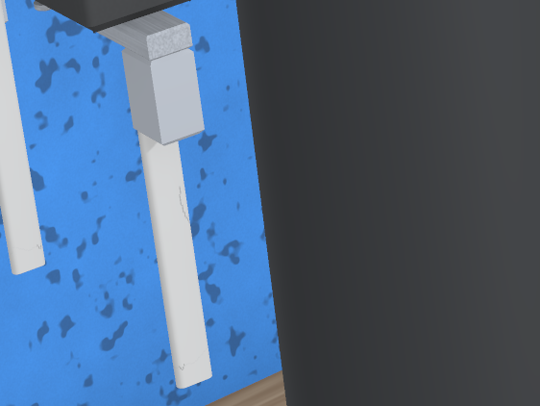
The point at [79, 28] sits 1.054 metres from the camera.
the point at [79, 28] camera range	1.054 metres.
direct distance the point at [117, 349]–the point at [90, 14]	0.396 metres.
